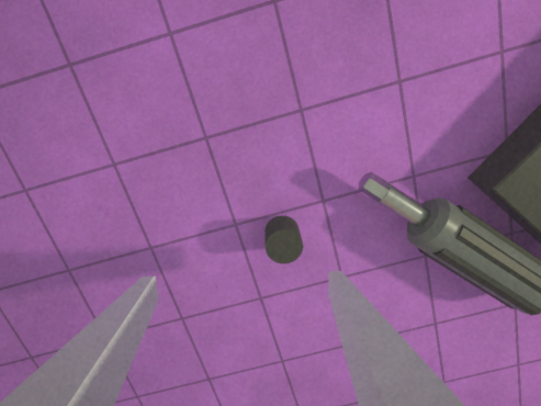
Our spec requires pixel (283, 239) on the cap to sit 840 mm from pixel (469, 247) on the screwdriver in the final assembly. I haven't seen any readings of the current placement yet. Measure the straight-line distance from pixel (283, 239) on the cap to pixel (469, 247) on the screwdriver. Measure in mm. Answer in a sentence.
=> Going straight from pixel (283, 239) on the cap to pixel (469, 247) on the screwdriver covers 77 mm.
